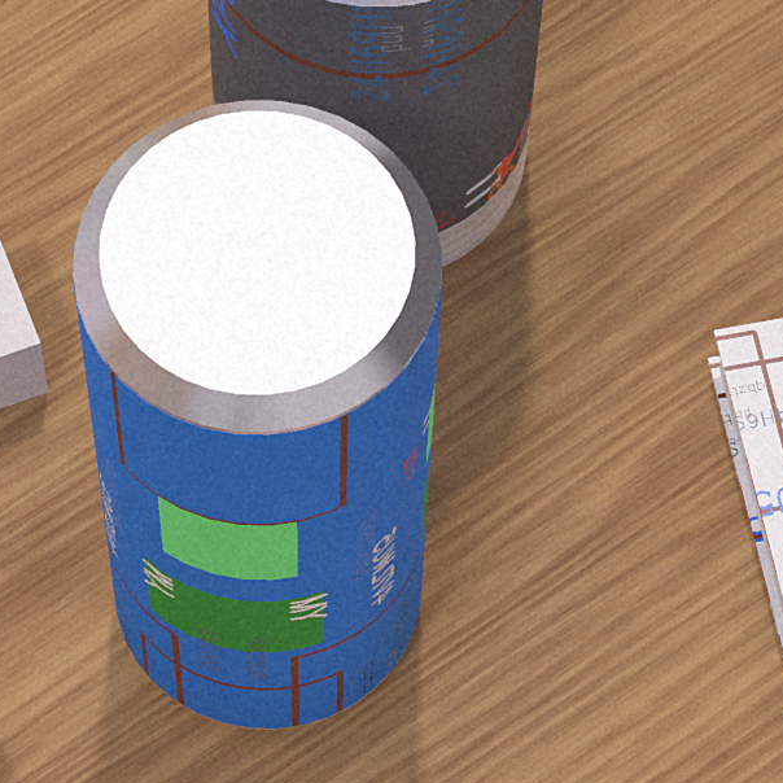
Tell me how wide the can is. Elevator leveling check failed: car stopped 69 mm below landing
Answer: Approx. 51 mm
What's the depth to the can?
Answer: Approx. 555 mm
